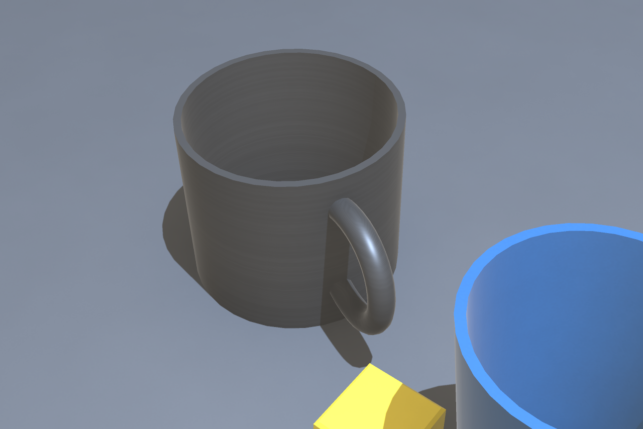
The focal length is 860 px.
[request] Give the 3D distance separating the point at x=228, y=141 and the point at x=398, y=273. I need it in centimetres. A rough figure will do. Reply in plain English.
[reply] I'd say 9 cm.
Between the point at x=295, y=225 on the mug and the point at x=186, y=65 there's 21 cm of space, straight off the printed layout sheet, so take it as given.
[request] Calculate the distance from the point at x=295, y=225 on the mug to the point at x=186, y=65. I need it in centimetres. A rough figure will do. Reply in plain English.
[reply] The answer is 21 cm.
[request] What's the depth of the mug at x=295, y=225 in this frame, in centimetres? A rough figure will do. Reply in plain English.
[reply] It's 30 cm away.
